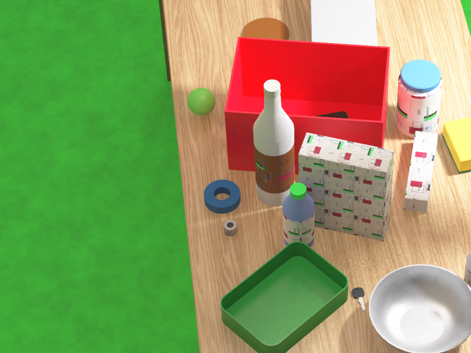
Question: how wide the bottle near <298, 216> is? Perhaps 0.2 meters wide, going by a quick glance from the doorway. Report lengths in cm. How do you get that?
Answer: Depth ≈ 287.5 cm
Endpoints: (283, 214), (314, 214)
Span in pixels = 314 − 283 = 31 px
Focal length ≈ 1560 px
Physical span = depth × span in pixels / focal length = 287.5 × 31 / 1560 = 5.7 cm
